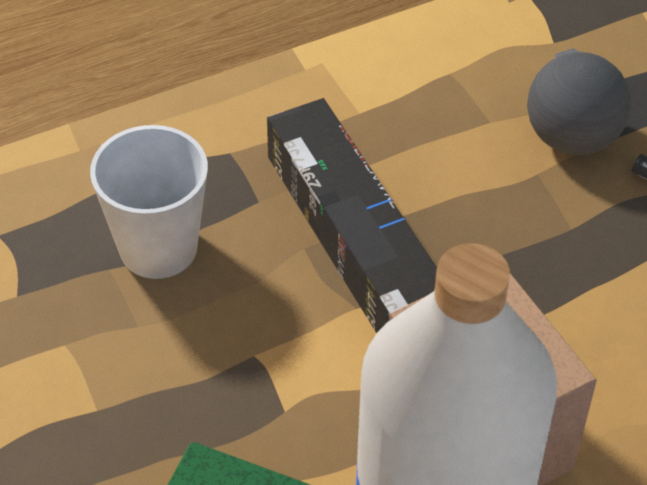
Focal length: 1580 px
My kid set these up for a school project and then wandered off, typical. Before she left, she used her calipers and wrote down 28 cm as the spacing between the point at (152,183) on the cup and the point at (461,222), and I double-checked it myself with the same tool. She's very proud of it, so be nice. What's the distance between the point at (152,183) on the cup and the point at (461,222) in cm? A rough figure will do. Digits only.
28
